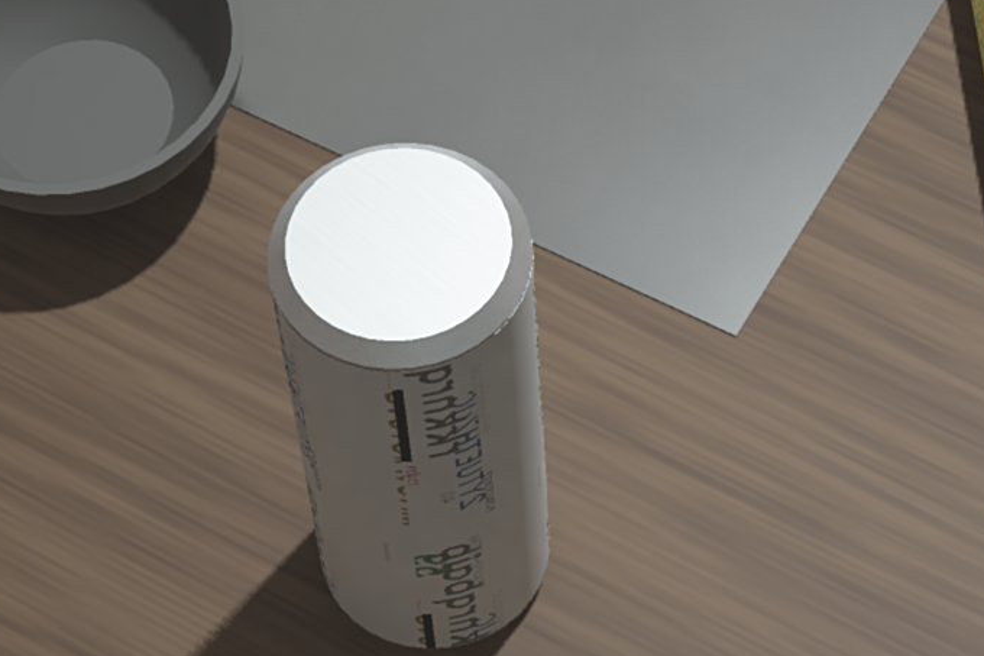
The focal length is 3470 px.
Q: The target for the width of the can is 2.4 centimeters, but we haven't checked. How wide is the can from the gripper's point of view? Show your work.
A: Depth ≈ 71.6 cm
Endpoints: (293, 403), (540, 389)
Span in pixels = √((540 − 293)² + (403 − 389)²) = 247 px
Physical span = depth × span in pixels ÷ focal length = 71.6 × 247 ÷ 3470 = 5.1 cm
